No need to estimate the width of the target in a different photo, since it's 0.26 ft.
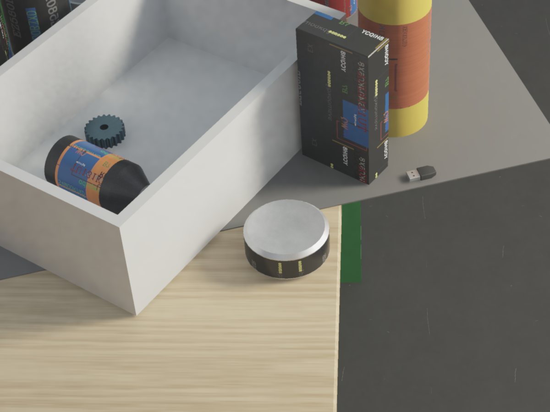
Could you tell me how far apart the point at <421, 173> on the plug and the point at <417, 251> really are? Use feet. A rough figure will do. 4
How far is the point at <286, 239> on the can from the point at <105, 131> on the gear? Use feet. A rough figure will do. 1
